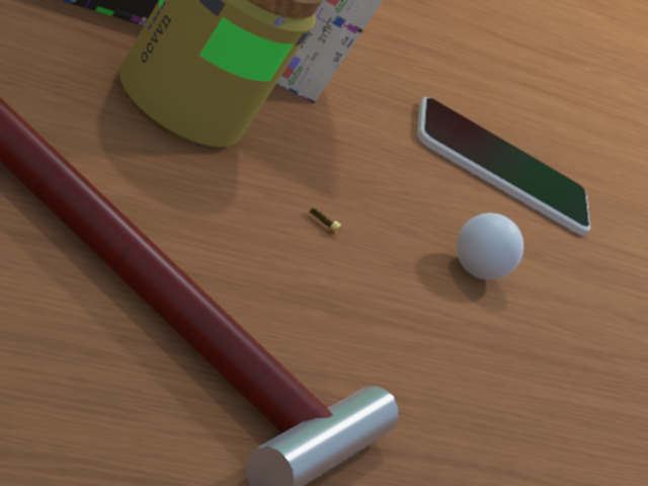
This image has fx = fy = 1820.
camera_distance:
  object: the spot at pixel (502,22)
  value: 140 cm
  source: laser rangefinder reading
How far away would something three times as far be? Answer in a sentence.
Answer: Going by the figure you gave, it's 420 cm.
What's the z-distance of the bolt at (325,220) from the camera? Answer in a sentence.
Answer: The depth is 98 cm.
